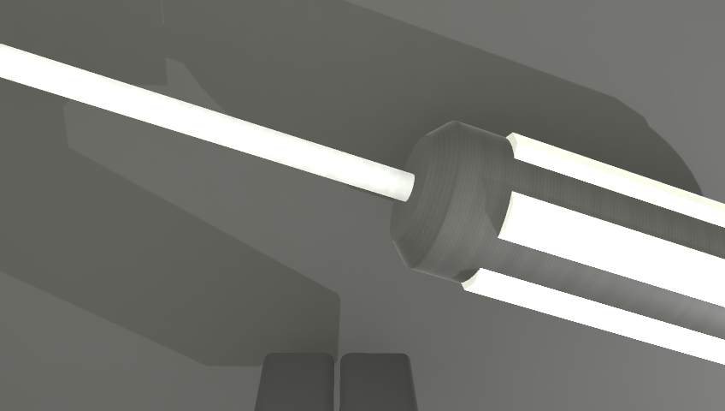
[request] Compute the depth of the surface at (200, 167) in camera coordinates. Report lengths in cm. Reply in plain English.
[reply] Relative to the camera, the surface at (200, 167) sits at a depth of 9.1 cm.
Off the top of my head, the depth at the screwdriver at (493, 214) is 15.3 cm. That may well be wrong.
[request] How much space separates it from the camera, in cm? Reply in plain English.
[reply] The distance between the lens and the screwdriver at (493, 214) is 7.2 cm.
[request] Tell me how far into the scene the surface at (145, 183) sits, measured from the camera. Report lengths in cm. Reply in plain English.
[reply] The z-distance from the camera to the surface at (145, 183) is 9.2 cm.
